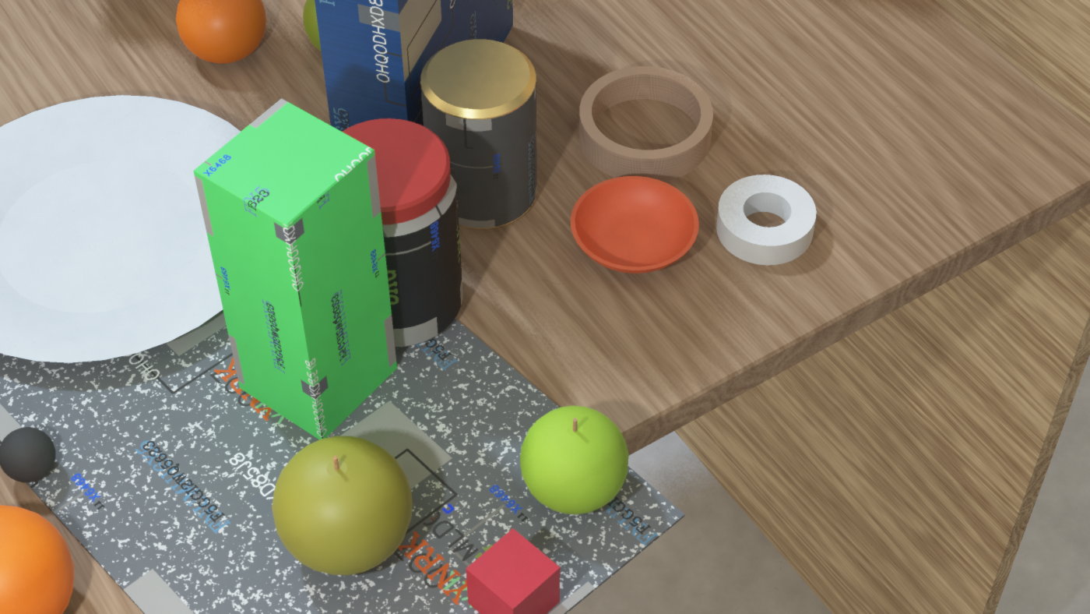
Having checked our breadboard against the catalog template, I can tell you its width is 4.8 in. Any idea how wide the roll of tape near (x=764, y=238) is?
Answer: I'd estimate 2.5 in.
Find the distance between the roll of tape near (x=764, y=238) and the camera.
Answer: Looks like 46.5 in.
